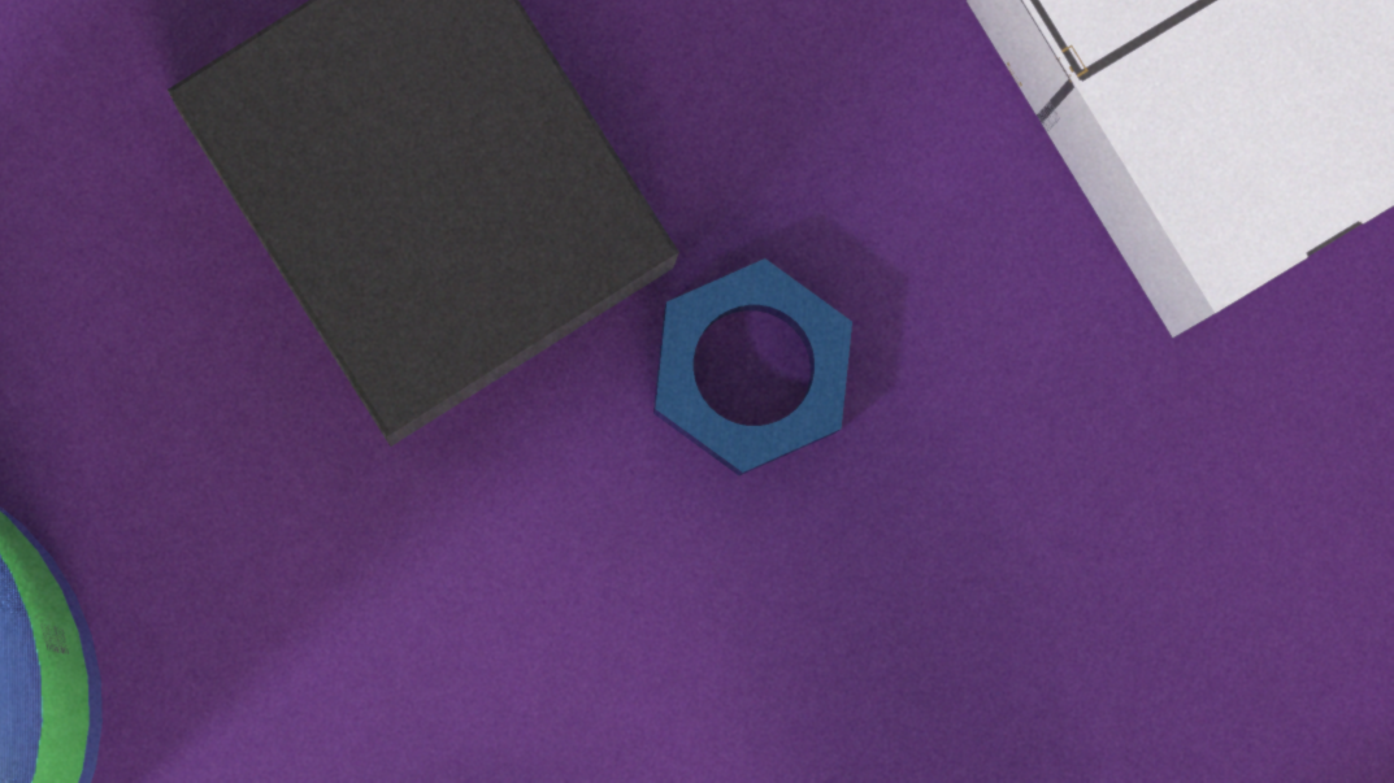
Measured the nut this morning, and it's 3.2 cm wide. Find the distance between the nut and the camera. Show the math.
Physical size = 3.2 cm (your figure)
Edge pixels: (659, 357), (846, 376)
Apparent size = sqrt((846 - 659)^2 + (376 - 357)^2) = 188 px
Focal length: about 6680 px
Distance = focal length * physical size / apparent size = 6680 * 3.2 / 188 = 113.7 cm
